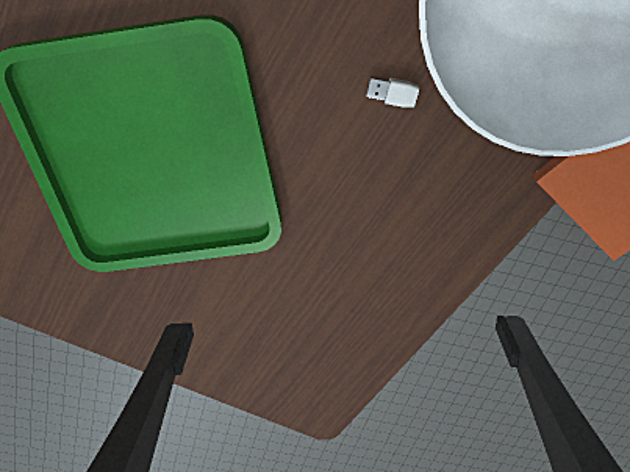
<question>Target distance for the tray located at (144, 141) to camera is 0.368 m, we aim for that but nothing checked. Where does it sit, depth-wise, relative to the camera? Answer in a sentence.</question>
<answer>Along the camera's viewing axis, the tray located at (144, 141) is 0.371 m out.</answer>
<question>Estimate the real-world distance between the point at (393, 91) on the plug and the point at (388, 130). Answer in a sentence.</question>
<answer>From the point at (393, 91) on the plug to the point at (388, 130) it is 0.031 m.</answer>
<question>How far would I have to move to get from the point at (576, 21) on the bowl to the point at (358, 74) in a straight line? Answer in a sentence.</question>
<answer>The distance from the point at (576, 21) on the bowl to the point at (358, 74) is 0.13 m.</answer>
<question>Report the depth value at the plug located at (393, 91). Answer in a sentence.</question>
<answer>The plug located at (393, 91) is at a depth of 0.345 m.</answer>
